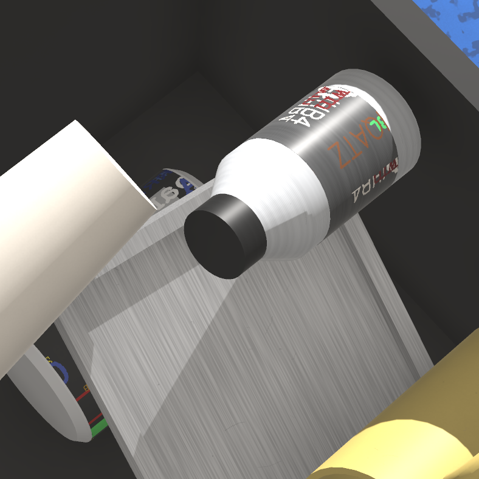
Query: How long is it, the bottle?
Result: ~10.6 cm
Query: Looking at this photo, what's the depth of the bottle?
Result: ~102 cm
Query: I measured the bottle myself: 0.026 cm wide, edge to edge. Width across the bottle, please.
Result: Roughly 4.8 cm. The 0.026 cm figure must have the wrong number or unit.
